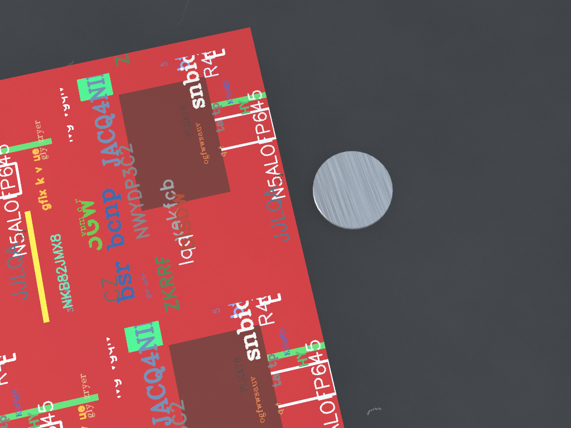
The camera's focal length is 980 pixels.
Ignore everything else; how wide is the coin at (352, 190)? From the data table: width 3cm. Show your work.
True span: about 3.0 cm, as given
Answer: 3.0 cm
